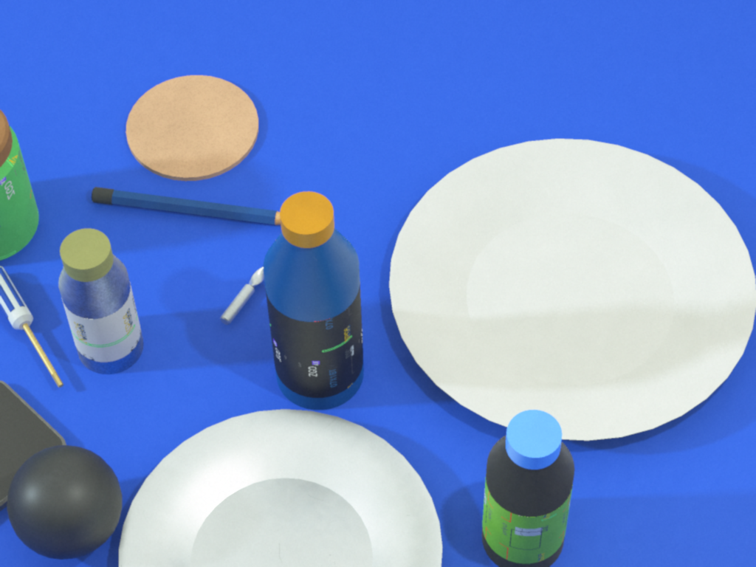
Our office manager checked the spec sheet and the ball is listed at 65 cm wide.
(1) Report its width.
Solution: Roughly 65 mm. The 65 cm figure must have the wrong number or unit.
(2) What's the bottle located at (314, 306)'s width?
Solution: 54 mm
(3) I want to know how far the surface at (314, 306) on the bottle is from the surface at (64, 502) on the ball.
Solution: 180 mm
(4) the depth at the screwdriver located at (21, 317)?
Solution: 1146 mm
